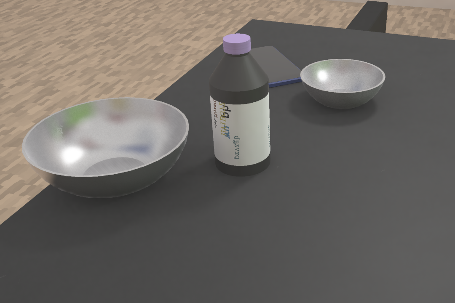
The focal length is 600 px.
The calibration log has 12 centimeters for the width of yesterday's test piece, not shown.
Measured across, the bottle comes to 7 centimeters.
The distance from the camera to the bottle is 66 centimeters.
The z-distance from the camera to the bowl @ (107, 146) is 75 centimeters.
